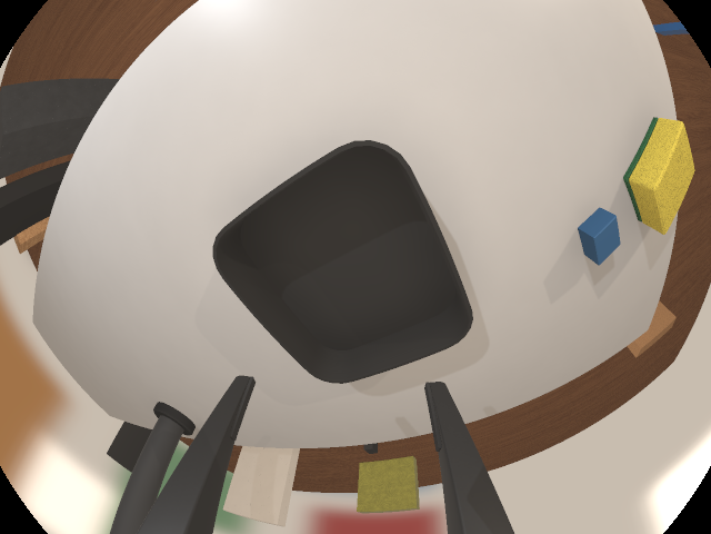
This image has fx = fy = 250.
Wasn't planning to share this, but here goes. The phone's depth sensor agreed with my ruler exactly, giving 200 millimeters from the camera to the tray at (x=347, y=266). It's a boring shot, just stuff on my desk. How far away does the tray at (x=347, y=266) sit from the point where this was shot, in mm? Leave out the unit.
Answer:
200
